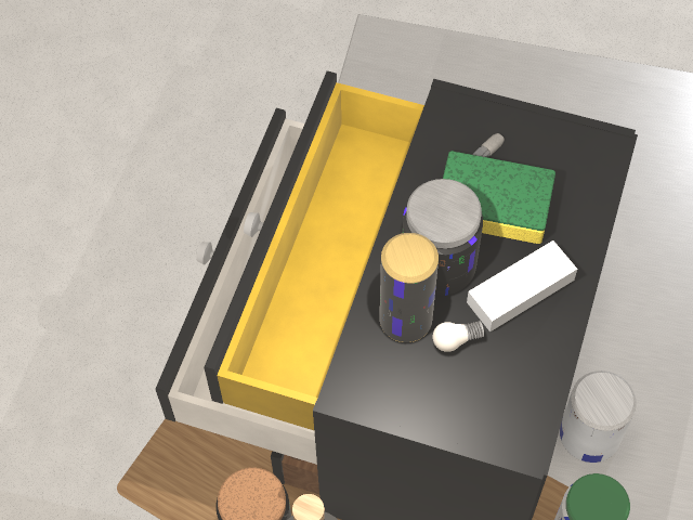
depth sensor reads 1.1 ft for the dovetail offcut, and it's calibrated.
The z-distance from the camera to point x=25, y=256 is 8.4 ft.
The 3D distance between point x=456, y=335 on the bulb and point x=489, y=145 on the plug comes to 0.8 ft.
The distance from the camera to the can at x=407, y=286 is 4 ft.
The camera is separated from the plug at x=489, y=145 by 4.7 ft.
